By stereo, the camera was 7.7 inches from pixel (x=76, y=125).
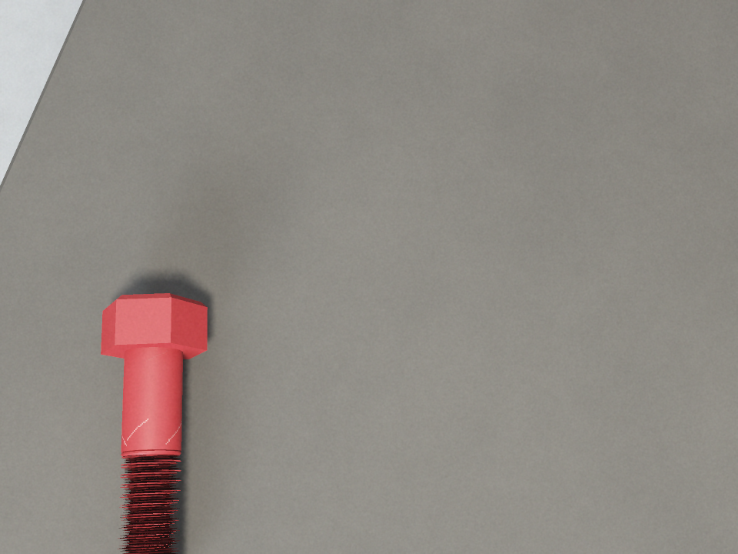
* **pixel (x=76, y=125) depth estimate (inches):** 7.7
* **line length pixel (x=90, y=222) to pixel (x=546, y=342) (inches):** 4
